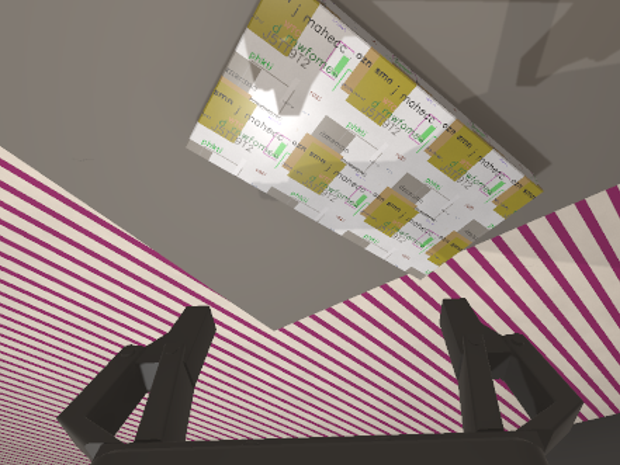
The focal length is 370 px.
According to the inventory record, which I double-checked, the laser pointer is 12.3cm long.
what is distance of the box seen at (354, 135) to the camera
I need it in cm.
It's roughly 21cm from the lens.

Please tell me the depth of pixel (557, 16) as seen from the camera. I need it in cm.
17.5cm.

